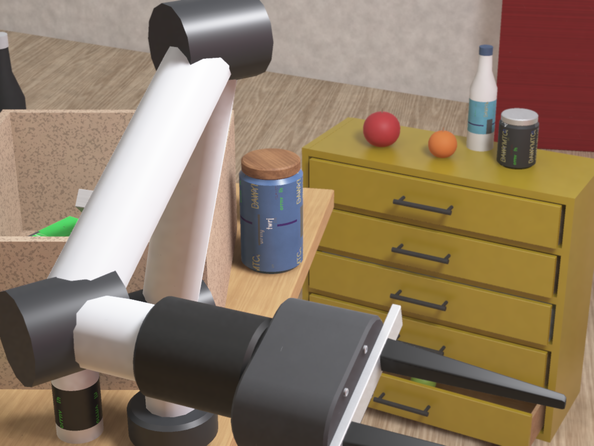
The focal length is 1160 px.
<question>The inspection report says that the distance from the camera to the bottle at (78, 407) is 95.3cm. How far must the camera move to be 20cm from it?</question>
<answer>75.3cm.</answer>
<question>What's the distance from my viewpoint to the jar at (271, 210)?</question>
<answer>121.5cm.</answer>
